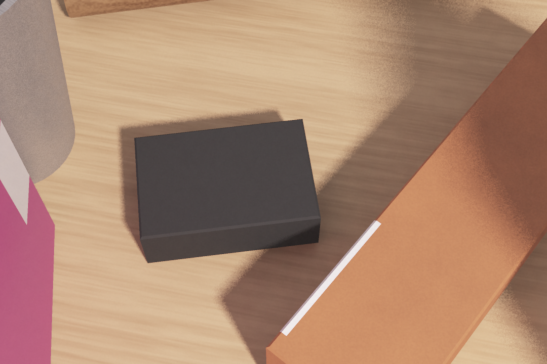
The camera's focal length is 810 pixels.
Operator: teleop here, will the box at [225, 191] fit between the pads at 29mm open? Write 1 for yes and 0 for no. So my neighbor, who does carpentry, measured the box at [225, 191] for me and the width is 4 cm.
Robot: 0
